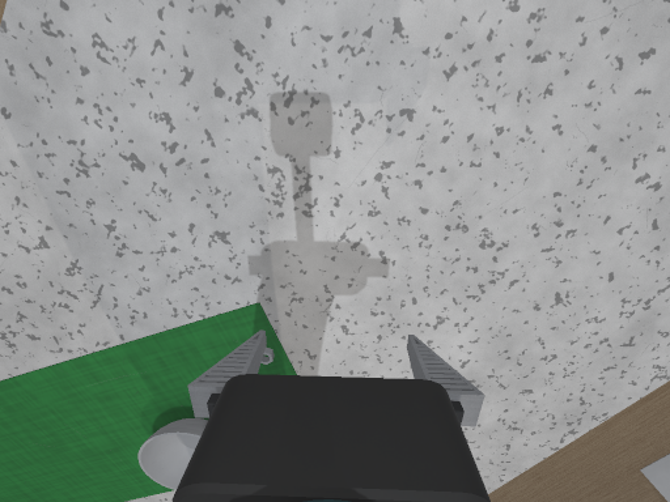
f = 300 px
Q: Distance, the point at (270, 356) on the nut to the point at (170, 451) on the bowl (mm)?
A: 206 millimetres
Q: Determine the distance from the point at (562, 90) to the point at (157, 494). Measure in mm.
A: 690 millimetres
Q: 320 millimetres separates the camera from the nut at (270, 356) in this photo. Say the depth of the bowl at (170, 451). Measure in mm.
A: 374 millimetres
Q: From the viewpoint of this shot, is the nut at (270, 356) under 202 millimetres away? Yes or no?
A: No
